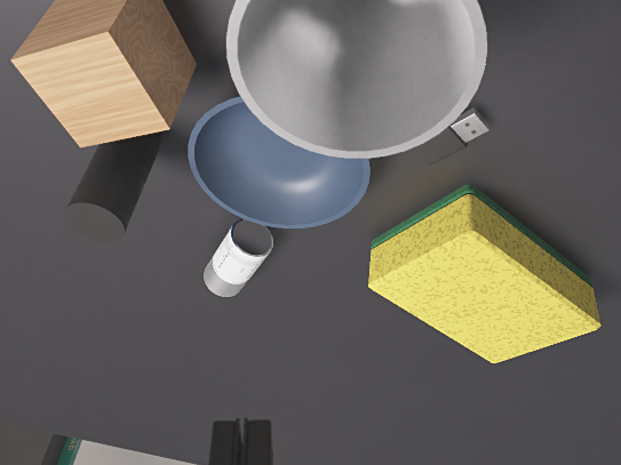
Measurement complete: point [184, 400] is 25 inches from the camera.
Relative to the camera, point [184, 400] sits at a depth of 25 inches.
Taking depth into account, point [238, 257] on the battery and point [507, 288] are 6 inches apart.
